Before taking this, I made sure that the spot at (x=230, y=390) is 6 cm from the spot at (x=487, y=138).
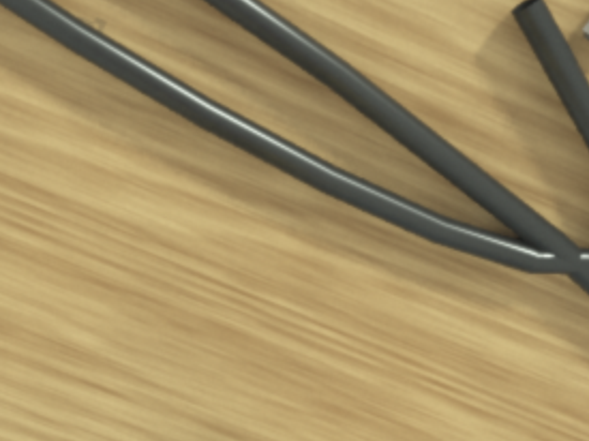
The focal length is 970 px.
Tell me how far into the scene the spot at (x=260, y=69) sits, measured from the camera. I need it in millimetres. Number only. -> 151
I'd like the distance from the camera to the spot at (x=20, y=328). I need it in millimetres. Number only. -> 161
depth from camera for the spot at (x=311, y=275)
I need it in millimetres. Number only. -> 162
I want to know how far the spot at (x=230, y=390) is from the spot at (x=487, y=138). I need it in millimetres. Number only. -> 60
